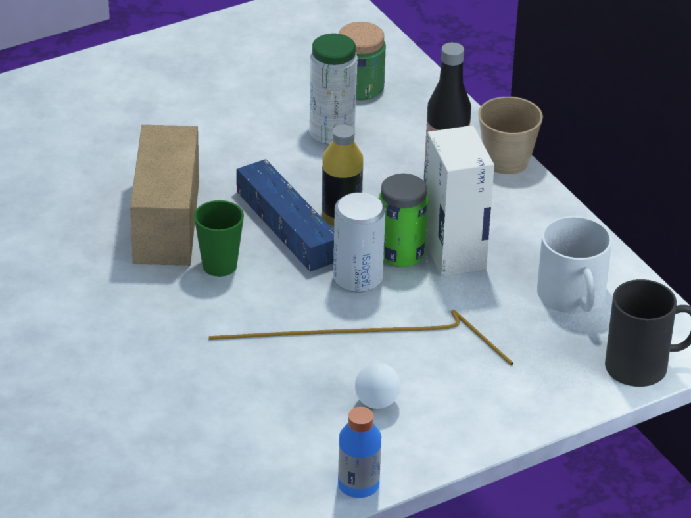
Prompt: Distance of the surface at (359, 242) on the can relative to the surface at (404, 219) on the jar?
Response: 0.08 m

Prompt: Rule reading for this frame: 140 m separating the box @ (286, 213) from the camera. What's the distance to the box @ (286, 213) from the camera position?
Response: That 140 m doesn't fit this picture. I'd estimate 3.17 m.

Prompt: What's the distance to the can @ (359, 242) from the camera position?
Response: 3.05 m

